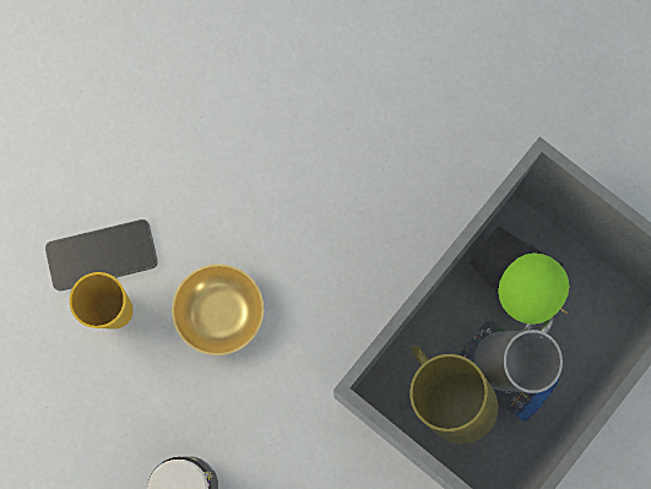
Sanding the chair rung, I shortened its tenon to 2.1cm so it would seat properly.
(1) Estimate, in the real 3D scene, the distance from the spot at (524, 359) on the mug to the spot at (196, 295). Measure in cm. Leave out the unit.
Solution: 44
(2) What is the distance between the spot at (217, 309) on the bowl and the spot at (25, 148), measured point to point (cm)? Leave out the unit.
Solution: 35
